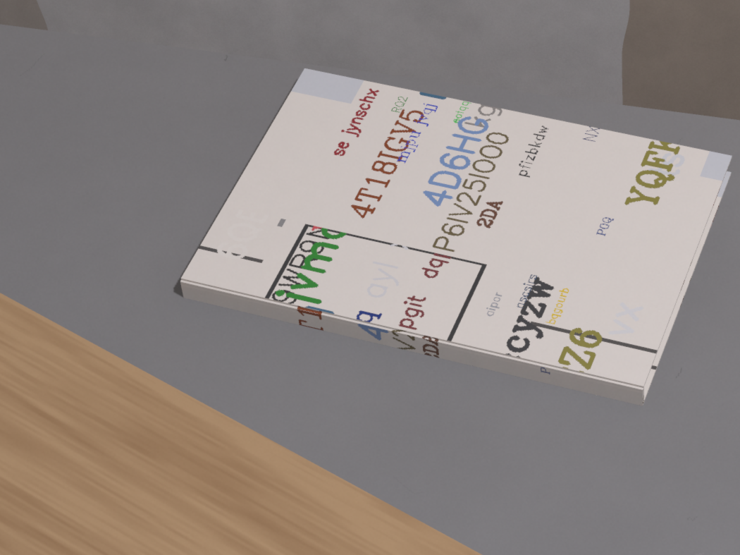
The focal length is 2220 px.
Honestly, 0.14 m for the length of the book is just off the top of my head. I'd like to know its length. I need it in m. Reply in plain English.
0.2 m, roughly.
